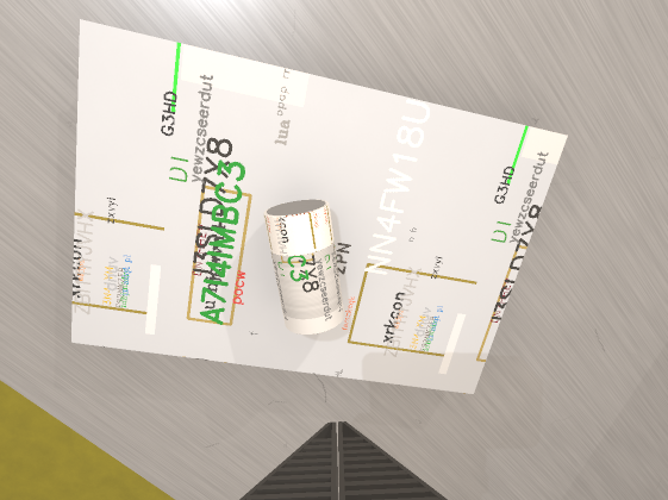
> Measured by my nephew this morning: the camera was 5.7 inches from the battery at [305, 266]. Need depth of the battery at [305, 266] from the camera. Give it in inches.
5.7
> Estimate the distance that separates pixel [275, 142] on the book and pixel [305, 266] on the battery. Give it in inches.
2
